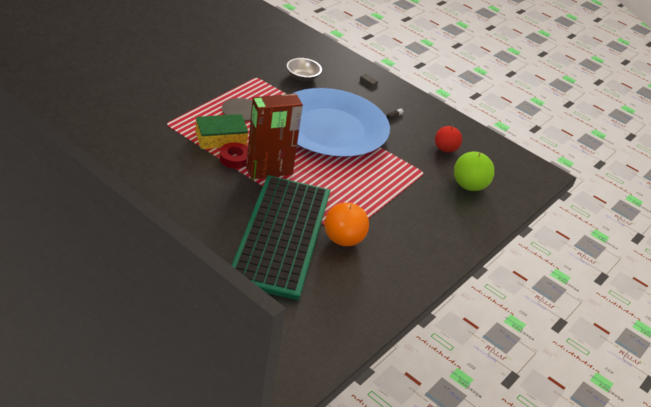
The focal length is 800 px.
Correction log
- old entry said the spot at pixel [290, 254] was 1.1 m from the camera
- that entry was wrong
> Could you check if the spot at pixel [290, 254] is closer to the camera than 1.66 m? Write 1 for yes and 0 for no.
1
